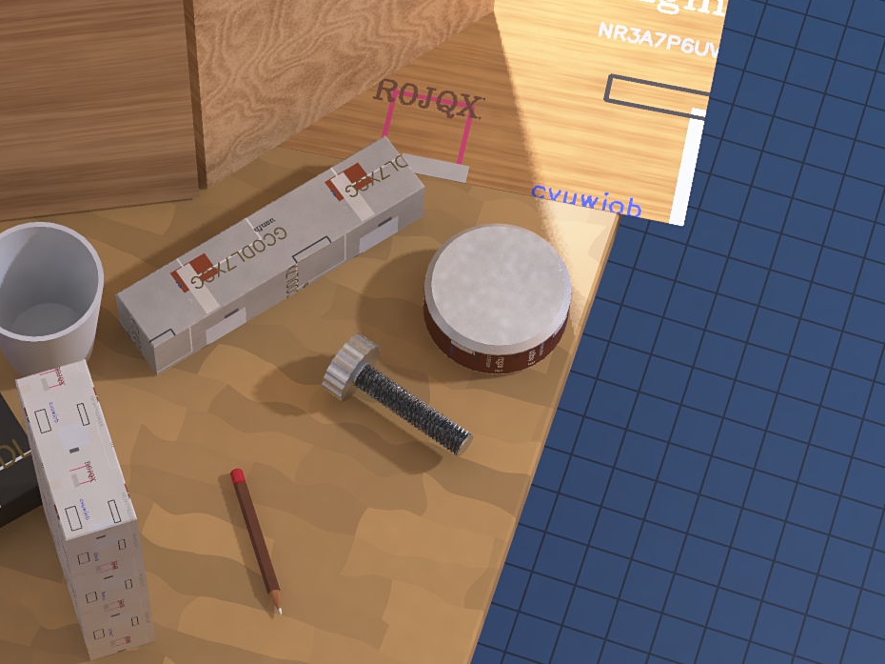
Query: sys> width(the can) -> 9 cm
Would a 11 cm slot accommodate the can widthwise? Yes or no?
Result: Yes
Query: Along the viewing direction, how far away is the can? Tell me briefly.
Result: 186 cm from the camera.
